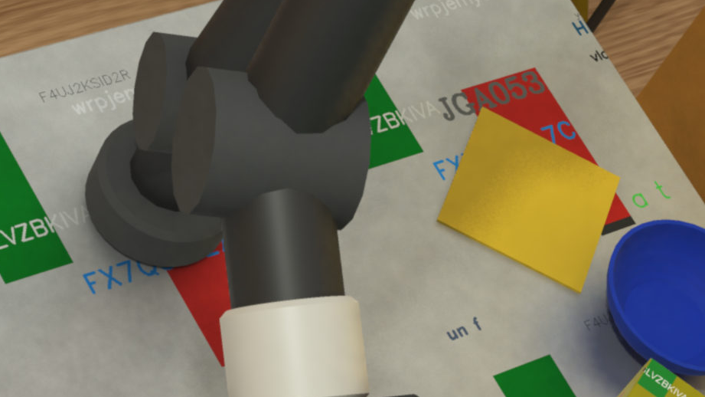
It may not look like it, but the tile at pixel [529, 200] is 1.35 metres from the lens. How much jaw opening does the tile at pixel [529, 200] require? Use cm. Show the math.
Distance ≈ 135.0 cm (given)
Edges: (459, 164), (599, 235)
Size in pixels = √((599 - 459)² + (235 - 164)²) = 157 px
Focal length ≈ 2640 px
Real size = distance · size in pixels / focal length = 135.0 · 157 / 2640 = 8.0 cm
